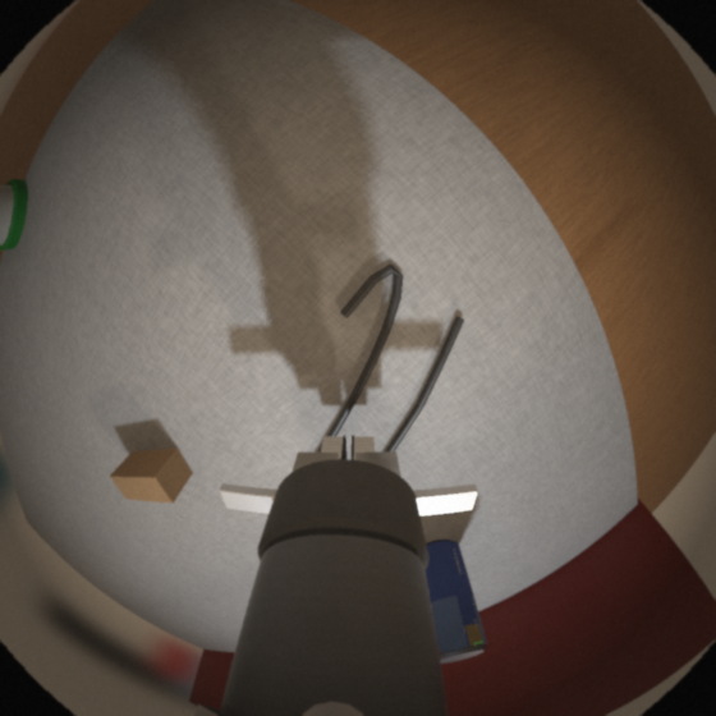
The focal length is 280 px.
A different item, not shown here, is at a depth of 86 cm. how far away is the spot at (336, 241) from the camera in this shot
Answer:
16 cm
